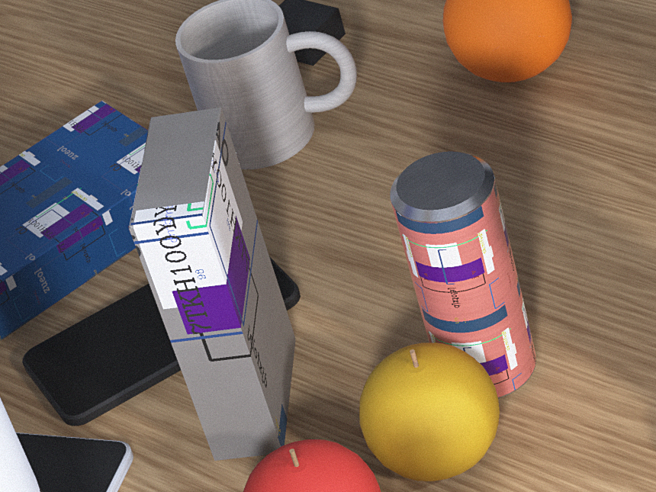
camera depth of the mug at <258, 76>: 136.6 centimetres
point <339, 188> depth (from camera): 137.5 centimetres
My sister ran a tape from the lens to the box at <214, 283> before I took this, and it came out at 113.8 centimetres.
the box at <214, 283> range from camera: 113.8 centimetres
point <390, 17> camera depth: 149.7 centimetres
